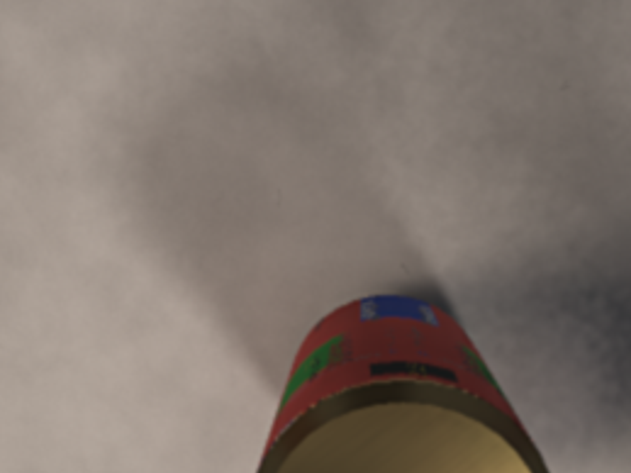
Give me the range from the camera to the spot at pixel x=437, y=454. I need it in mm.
Approximately 152 millimeters.

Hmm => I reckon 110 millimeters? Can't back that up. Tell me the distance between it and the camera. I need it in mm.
Approximately 152 millimeters.

